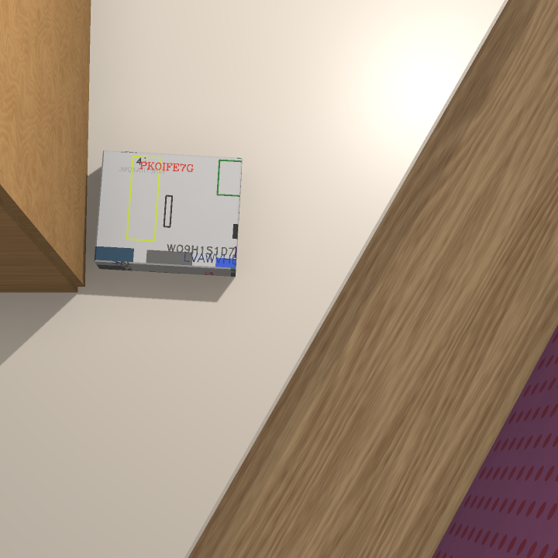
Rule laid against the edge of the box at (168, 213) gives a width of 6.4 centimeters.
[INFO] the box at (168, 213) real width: 6.4 centimeters
